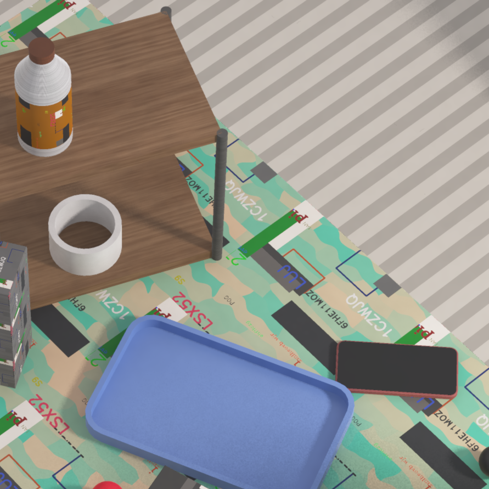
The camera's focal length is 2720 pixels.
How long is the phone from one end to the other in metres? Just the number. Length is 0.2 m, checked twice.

0.2

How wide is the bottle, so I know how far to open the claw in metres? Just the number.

0.09

